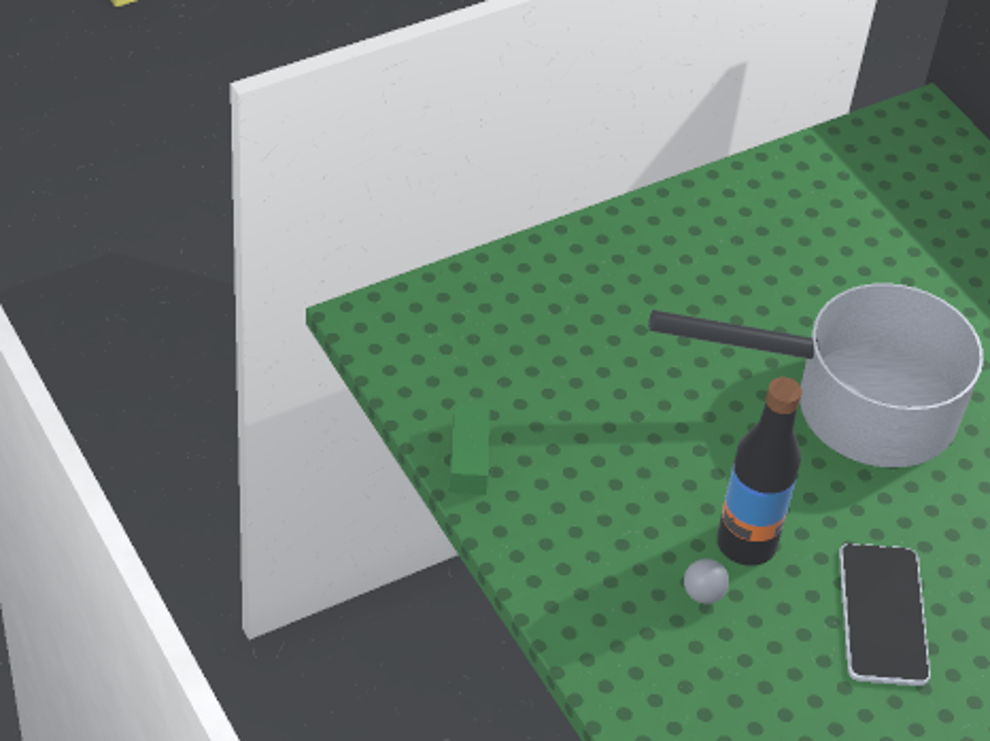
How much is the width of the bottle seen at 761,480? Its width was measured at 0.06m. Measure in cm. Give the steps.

True span ≈ 6.0 cm (given)
No estimate is needed, so the answer is 6.0 cm.
